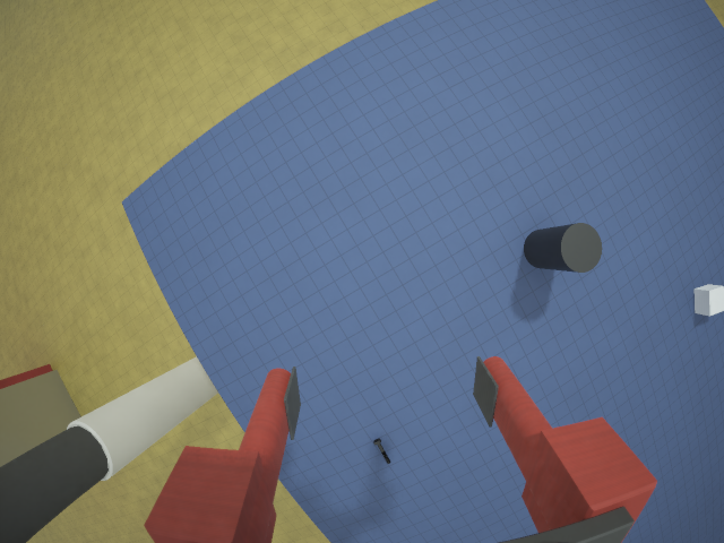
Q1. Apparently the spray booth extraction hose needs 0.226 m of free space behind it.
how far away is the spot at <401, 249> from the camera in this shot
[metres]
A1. 0.334 m.

